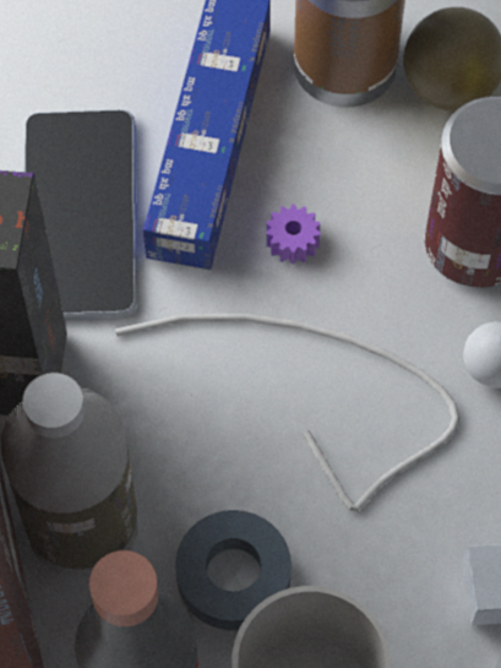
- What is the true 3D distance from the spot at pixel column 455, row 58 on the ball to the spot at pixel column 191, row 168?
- 180mm
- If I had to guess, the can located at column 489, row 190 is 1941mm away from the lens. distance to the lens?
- 1013mm
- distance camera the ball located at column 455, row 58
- 1125mm
